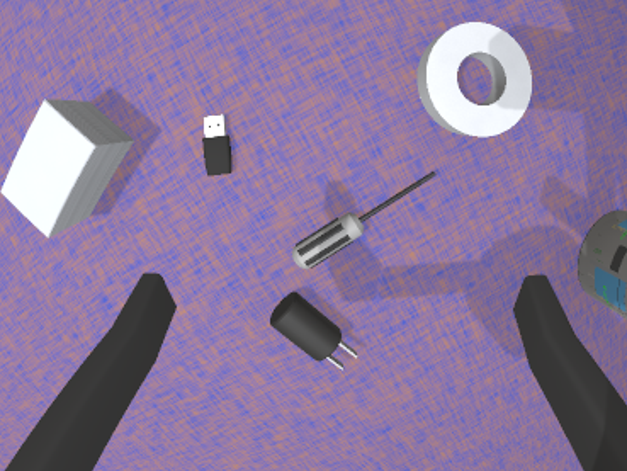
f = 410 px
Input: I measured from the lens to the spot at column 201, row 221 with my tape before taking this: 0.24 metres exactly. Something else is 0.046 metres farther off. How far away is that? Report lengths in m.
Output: Going by the figure you gave, it's 0.286 metres.
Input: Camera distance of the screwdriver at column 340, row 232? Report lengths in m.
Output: 0.228 metres.
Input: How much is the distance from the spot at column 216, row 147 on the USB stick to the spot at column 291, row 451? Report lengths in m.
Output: It comes to 0.23 metres.
